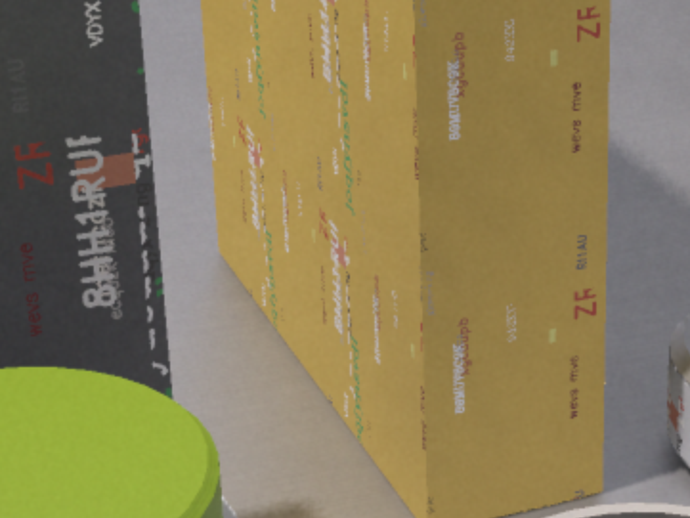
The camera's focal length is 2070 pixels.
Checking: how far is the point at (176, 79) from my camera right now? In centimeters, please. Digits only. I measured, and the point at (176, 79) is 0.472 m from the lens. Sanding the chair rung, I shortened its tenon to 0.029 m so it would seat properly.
47.2
